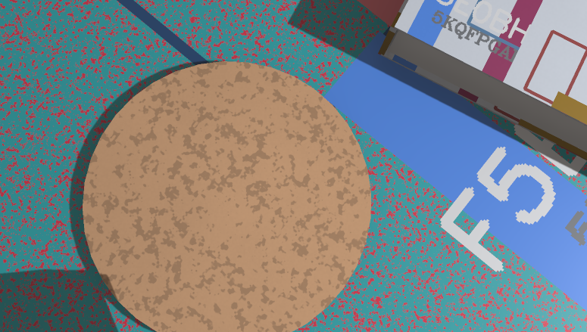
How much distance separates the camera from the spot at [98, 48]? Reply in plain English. Relative to the camera, the spot at [98, 48] sits at a depth of 19 centimetres.
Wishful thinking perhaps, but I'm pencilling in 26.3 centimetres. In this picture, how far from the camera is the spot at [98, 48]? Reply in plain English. In camera coordinates, the spot at [98, 48] has a depth of 19 centimetres.
